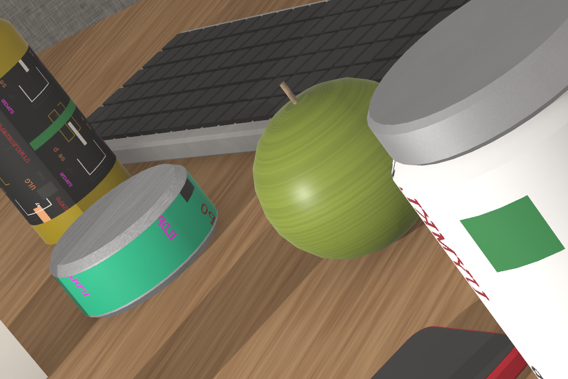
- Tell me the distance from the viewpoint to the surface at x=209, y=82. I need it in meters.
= 1.141
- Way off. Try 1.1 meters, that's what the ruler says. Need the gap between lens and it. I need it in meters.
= 1.1
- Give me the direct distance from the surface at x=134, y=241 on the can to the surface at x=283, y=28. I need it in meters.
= 0.233
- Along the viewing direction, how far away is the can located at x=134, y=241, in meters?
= 0.904
